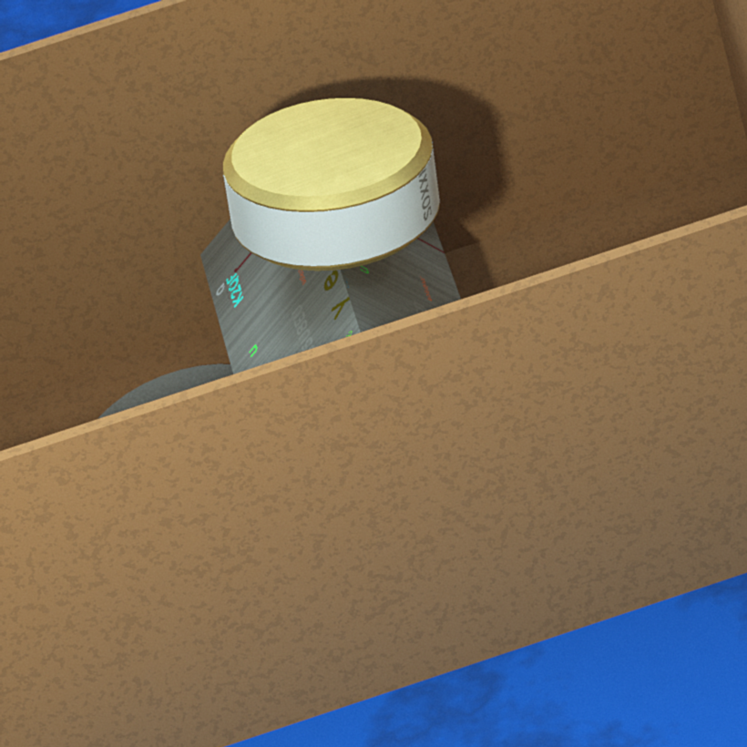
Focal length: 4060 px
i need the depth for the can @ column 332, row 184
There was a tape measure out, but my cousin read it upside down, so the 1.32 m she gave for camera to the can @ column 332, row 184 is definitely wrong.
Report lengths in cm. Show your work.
Actual size ≈ 8.3 cm
Edge pixels: (228, 197), (435, 171)
Size in the image = √((435 - 228)² + (197 - 171)²) = 209 px
Depth = focal length · actual size / size in the image = 4060 · 8.3 / 209 = 161.2 cm
